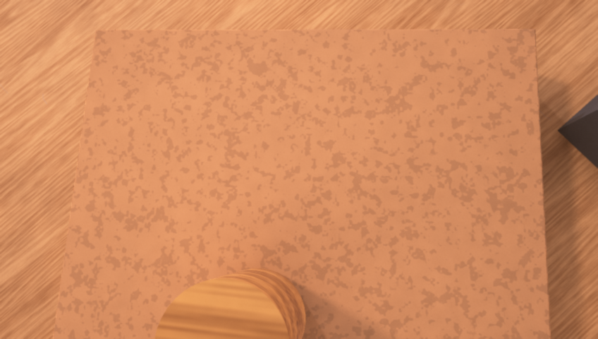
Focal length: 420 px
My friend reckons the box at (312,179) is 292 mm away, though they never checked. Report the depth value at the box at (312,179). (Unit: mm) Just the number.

196

